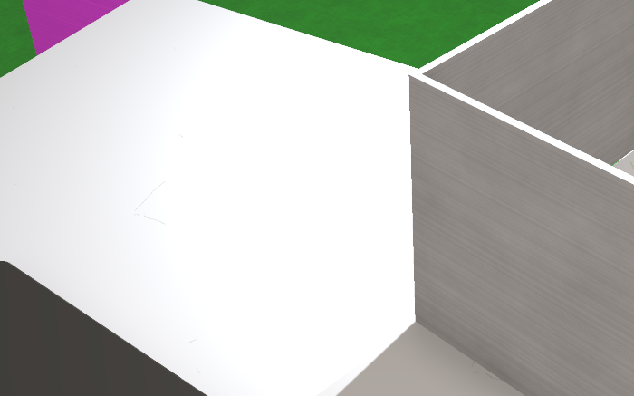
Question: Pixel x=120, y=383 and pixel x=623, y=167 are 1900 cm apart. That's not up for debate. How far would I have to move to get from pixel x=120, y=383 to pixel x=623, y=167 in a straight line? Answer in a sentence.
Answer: Roughly 38 cm. The 1900 cm figure must have the wrong number or unit.

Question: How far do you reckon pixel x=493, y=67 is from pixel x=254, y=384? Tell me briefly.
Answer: 28 cm or so.

